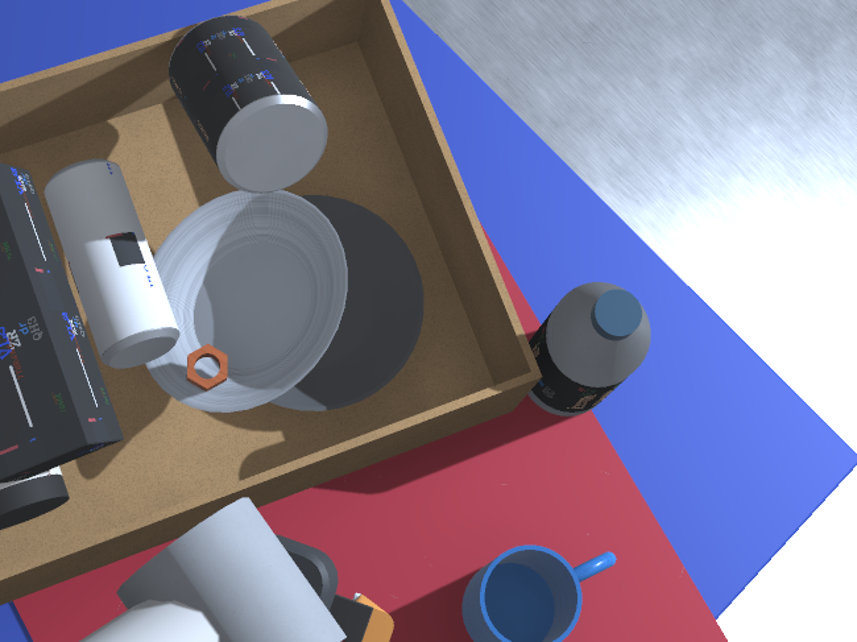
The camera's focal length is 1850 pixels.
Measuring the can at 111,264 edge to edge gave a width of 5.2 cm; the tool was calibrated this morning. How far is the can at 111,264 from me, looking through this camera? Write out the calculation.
Physical size ~ 5.2 cm (from the question)
Endpoints: (73, 275), (149, 249)
Apparent size = sqrt((149 - 73)**2 + (275 - 249)**2) = 80 px
Depth = focal length * physical size / apparent size = 1850 * 5.2 / 80 = 120.2 cm
